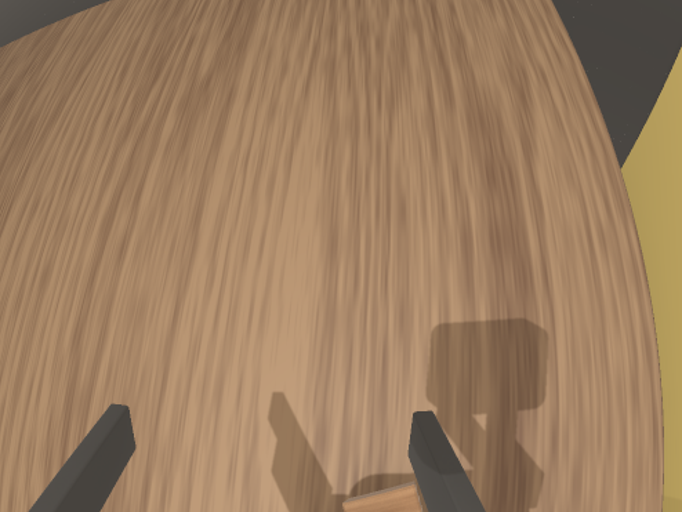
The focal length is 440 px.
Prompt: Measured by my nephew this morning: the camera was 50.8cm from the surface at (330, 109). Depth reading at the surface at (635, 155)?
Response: 116.1cm.

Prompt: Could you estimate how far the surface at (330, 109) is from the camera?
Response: 50.8cm.

